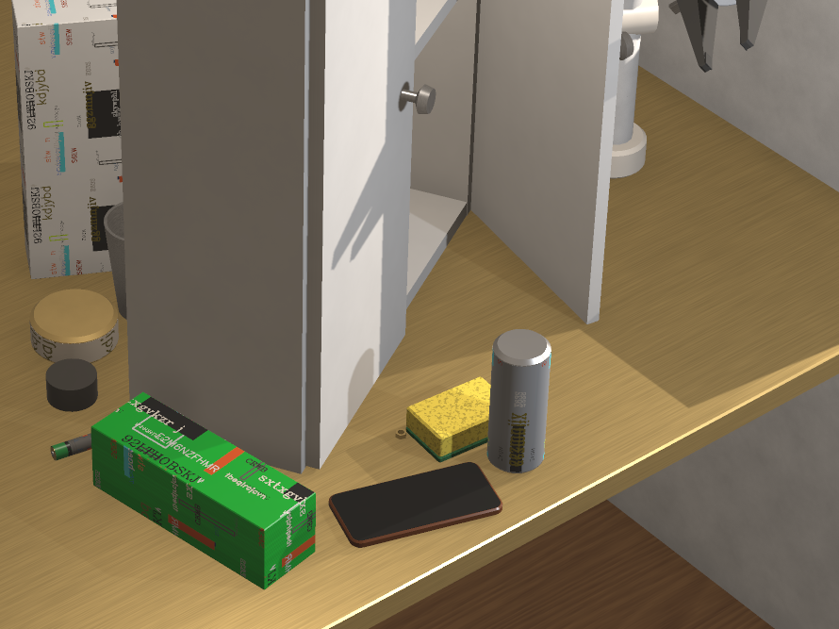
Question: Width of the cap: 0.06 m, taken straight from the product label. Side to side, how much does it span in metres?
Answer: You said it's 0.06 m.

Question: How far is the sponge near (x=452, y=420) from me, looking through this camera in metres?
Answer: 3.66 m.

